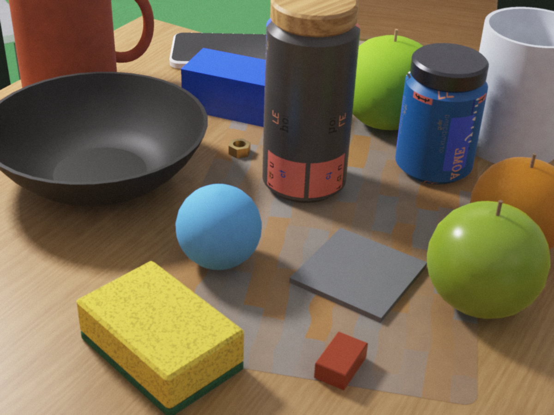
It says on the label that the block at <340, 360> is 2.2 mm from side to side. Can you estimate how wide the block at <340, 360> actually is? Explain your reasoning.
2.2 mm can't be right, so I'll go by the picture.
Depth ≈ 49.8 cm
Endpoints: (325, 349), (356, 370)
Span in the image = √((356 − 325)² + (370 − 349)²) = 37 px
Focal length ≈ 860 px
True span = depth × span in the image / focal length = 49.8 × 37 / 860 = 2.1 cm
